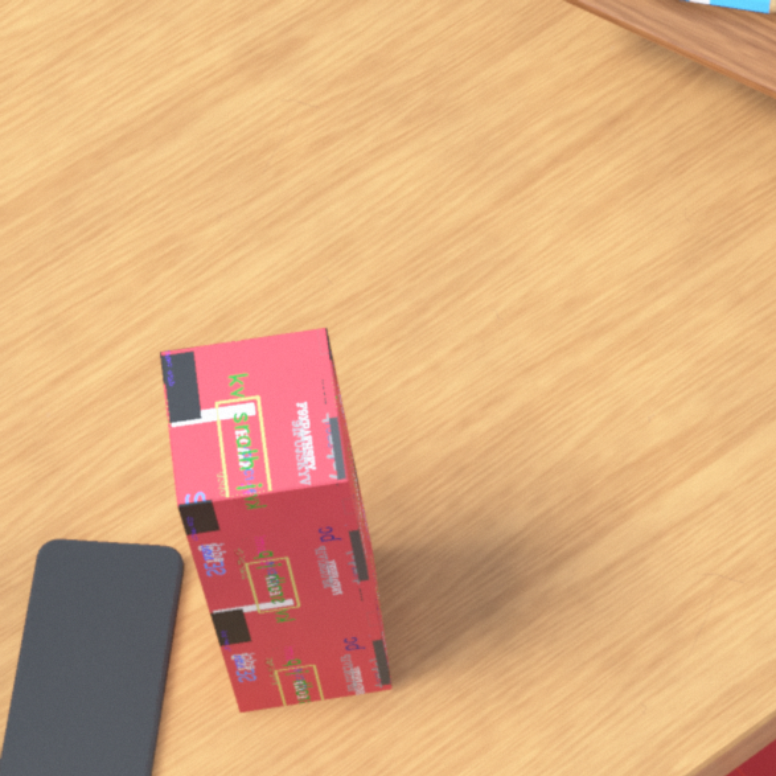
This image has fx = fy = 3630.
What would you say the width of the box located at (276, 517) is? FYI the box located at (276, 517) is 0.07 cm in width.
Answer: About 0.07 meters, going by the photo. Is 0.07 cm a typo?
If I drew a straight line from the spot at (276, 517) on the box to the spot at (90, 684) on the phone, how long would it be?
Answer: 0.2 meters
